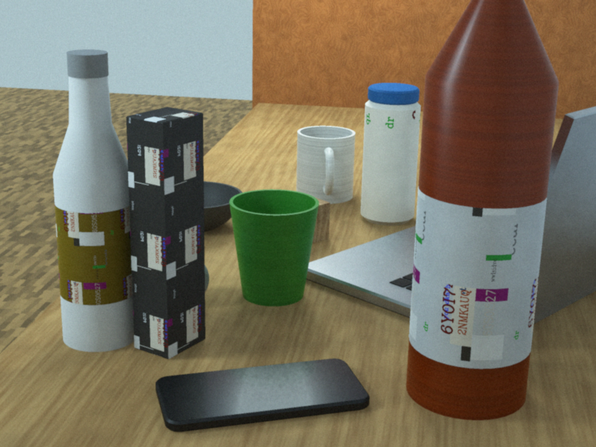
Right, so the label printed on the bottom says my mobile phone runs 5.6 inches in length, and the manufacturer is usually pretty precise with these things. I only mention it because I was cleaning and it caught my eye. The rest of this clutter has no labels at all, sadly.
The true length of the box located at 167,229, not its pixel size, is 7.6 inches.
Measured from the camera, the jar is 41.3 inches away.
